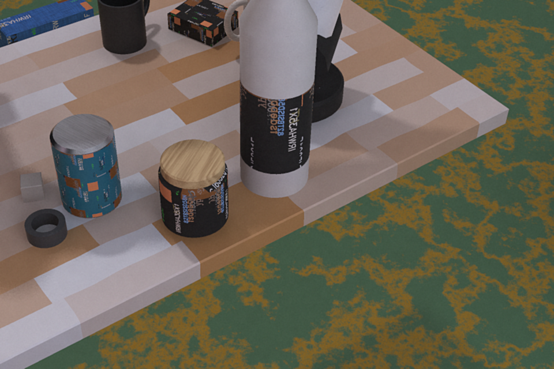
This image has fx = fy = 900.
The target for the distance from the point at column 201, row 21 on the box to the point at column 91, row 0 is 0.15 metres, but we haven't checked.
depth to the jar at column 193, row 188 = 1.02 metres
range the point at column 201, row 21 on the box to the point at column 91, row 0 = 1.85 metres
